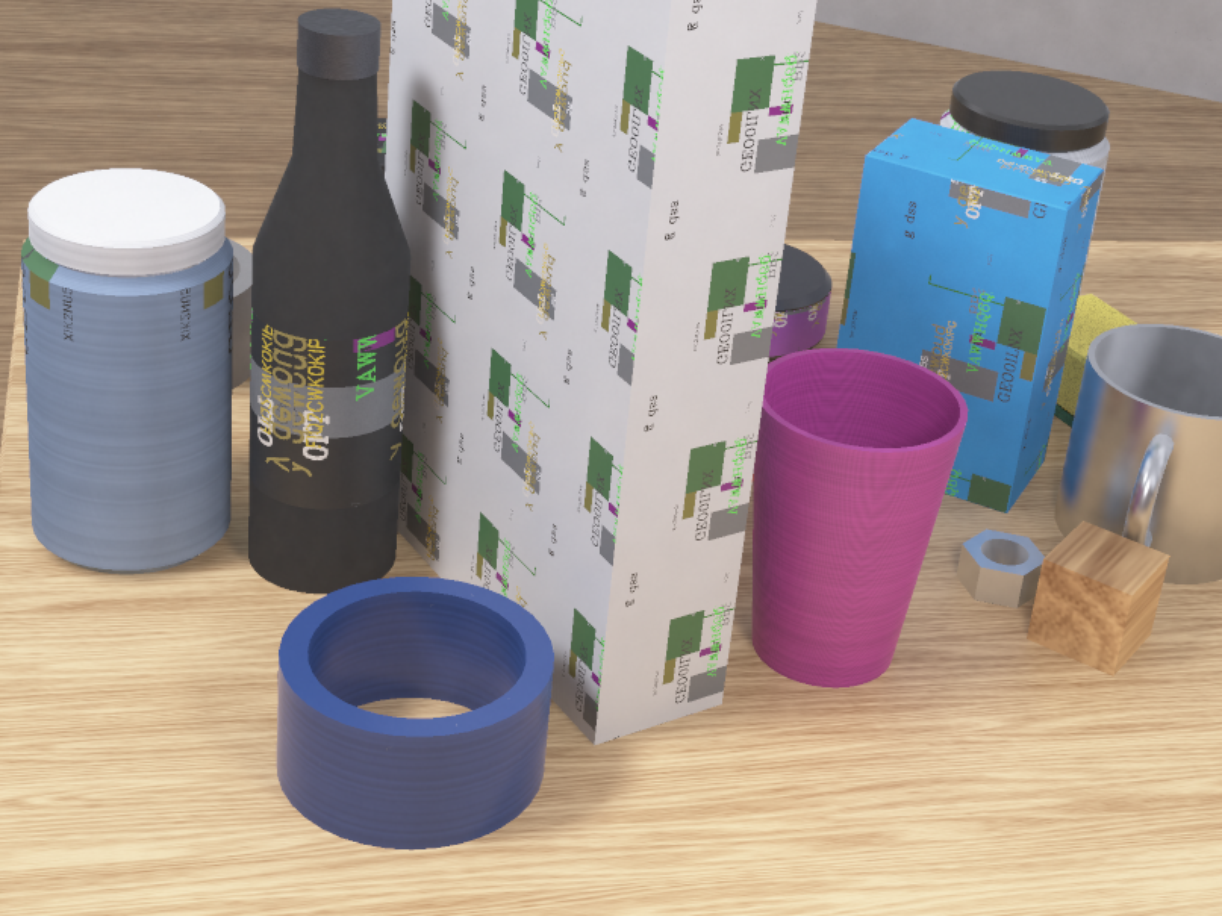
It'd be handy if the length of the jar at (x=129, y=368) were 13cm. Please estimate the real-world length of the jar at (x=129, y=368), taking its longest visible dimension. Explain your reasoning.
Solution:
Distance from the camera ≈ 84.0 cm
Edge pixels: (127, 168), (127, 573)
Span in pixels = 573 − 168 = 405 px
Focal length ≈ 2130 px
Real span = distance from the camera × span in pixels ÷ focal length = 84.0 × 405 ÷ 2130 = 16.0 cm
